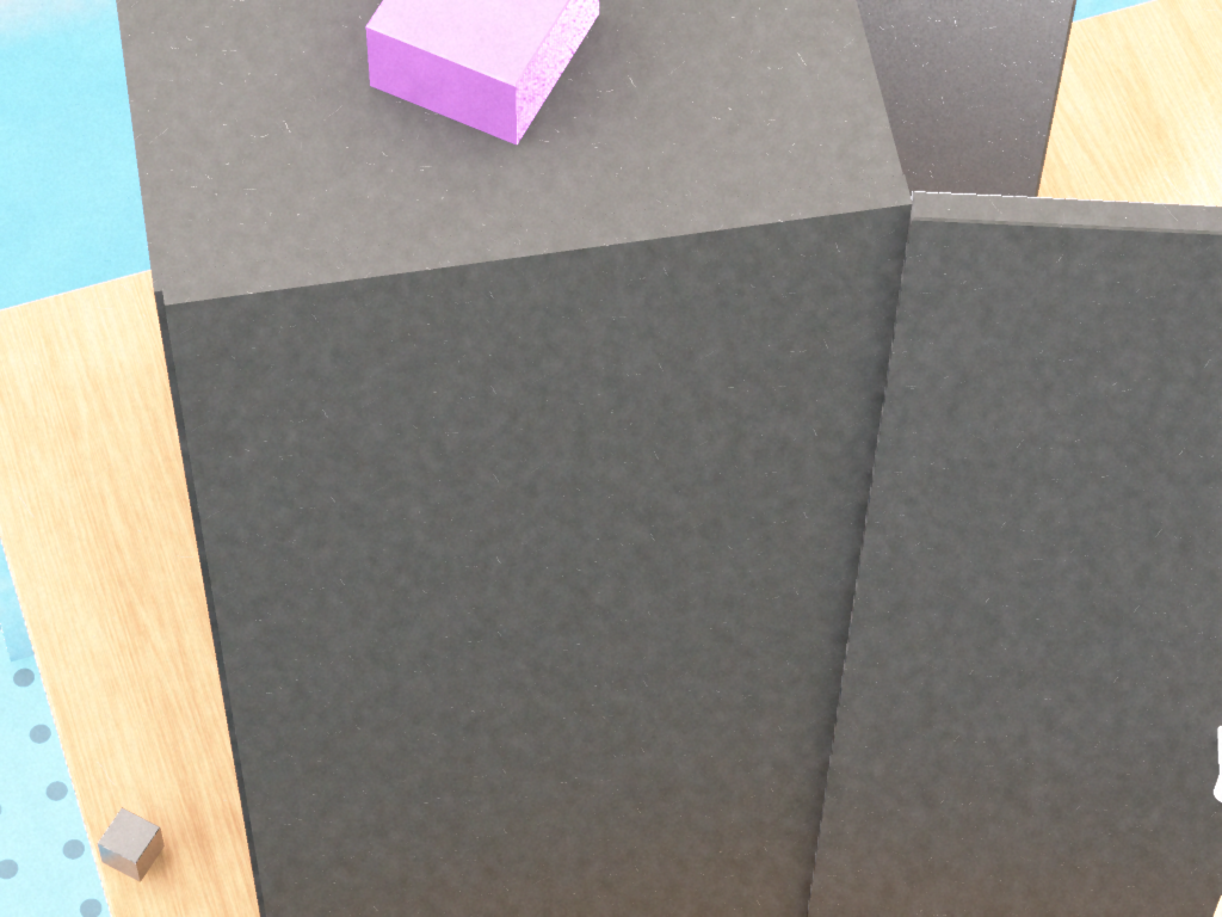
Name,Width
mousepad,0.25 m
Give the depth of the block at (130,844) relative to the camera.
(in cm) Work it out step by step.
Physical size ≈ 3.2 cm
Endpoints: (108, 829), (154, 860)
Size in the image = √((154 − 108)² + (860 − 829)²) = 55 px
Focal length ≈ 3540 px
Depth = focal length × physical size ÷ size in the image = 3540 × 3.2 ÷ 55 = 206.0 cm
